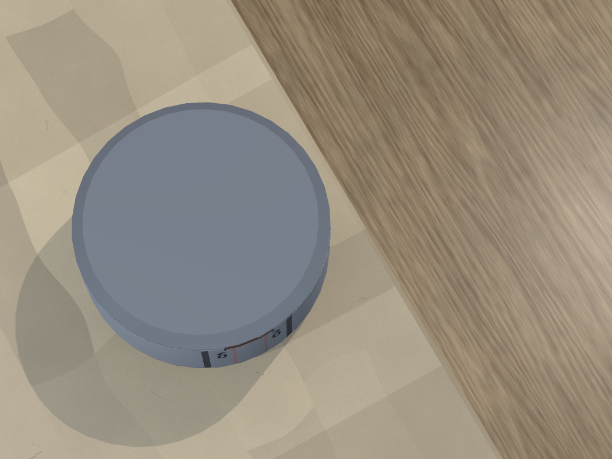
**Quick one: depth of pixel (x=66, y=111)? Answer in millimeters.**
approximately 626 mm

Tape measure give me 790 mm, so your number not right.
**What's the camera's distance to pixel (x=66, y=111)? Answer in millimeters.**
790 mm

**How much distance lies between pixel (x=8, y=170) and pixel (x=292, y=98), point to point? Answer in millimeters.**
approximately 1149 mm

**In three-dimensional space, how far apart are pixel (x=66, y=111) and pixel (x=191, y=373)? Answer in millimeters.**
approximately 132 mm

